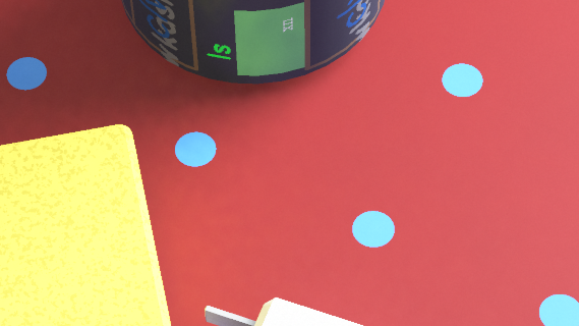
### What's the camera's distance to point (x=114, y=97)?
approximately 59.2cm

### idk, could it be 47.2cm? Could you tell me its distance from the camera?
approximately 59.2cm

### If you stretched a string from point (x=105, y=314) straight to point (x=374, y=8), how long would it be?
approximately 13.1cm

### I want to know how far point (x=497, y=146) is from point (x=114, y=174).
approximately 11.2cm

